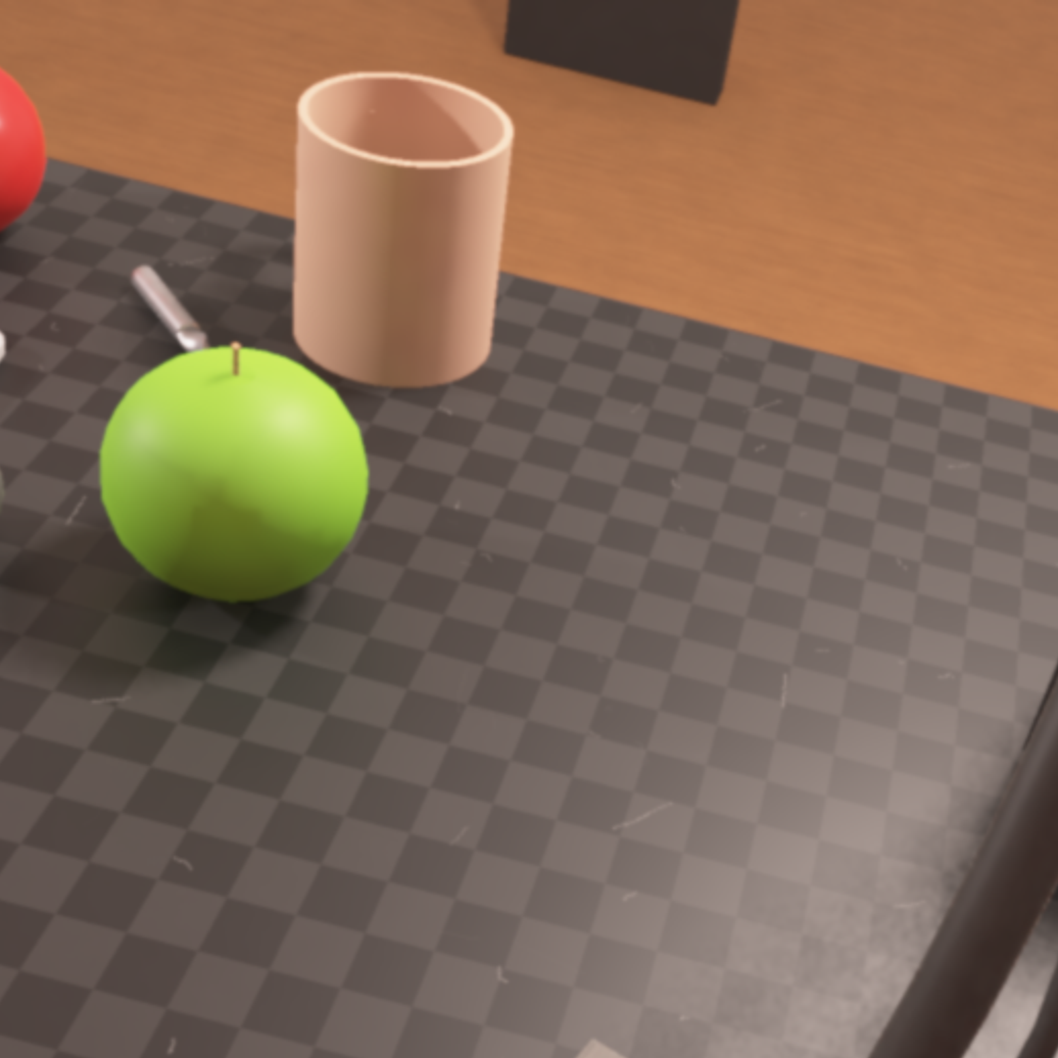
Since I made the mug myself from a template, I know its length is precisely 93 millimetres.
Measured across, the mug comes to 58 millimetres.
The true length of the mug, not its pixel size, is 93 millimetres.
